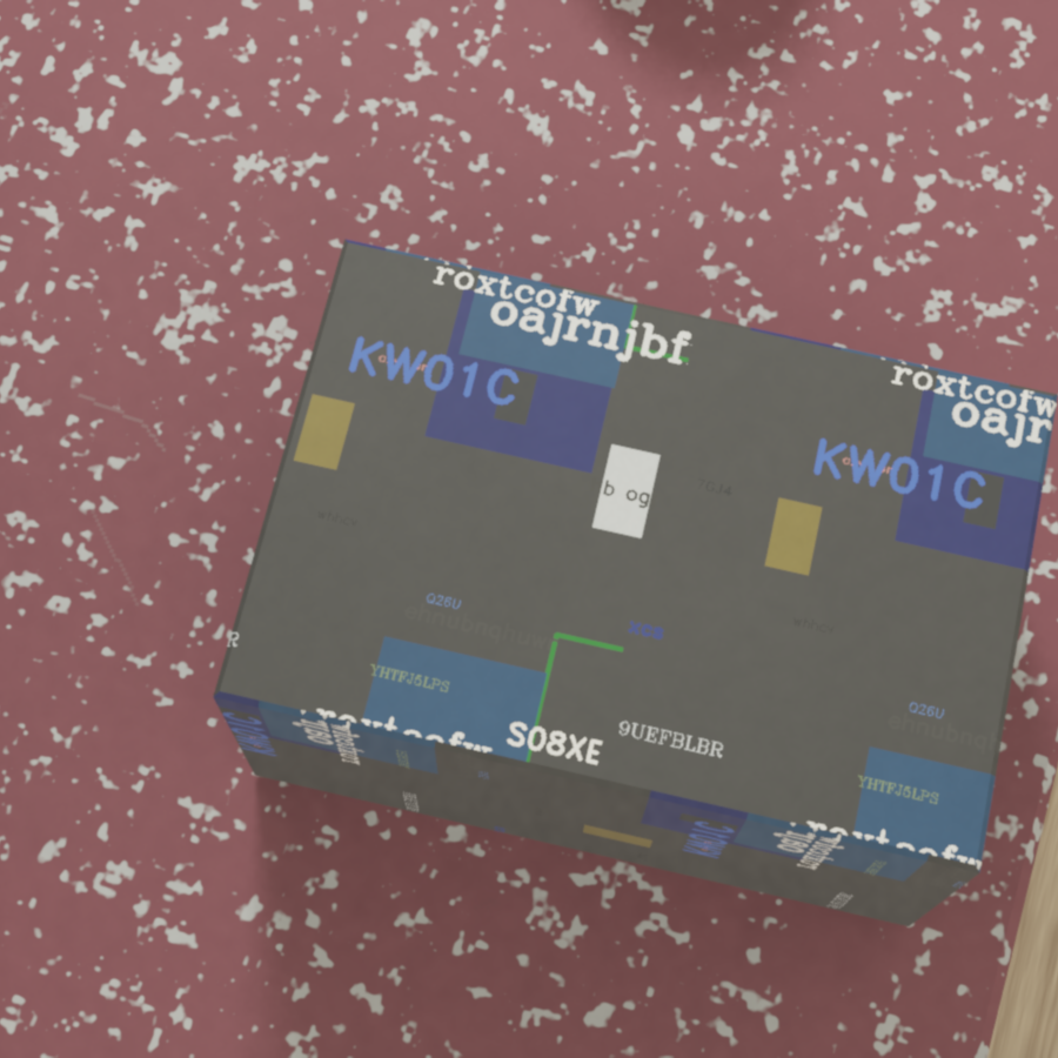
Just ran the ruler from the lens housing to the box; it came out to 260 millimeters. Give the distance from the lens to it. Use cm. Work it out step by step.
Depth = 26.0 cm (given)
Answer: 26.0 cm
